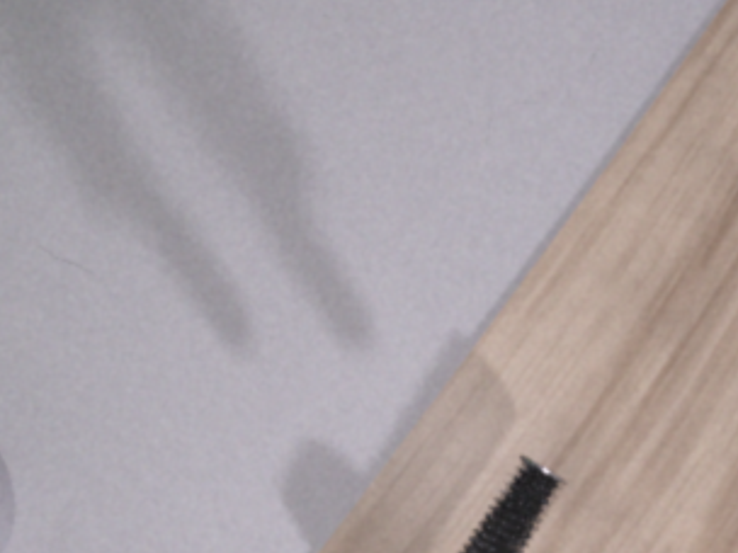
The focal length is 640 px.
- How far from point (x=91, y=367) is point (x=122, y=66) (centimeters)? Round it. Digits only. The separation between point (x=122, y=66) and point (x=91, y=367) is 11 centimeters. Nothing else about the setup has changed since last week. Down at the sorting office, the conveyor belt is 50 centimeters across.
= 11
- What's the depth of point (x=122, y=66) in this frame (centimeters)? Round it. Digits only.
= 22
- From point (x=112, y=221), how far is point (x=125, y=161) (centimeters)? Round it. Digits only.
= 2
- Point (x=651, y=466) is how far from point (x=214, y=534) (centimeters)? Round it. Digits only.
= 13
